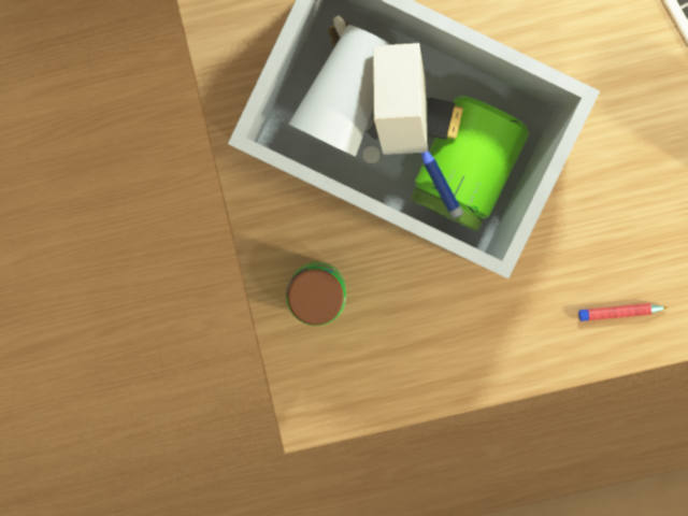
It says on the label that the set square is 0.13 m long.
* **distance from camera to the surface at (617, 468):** 2.4 m.
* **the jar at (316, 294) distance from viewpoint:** 1.4 m.
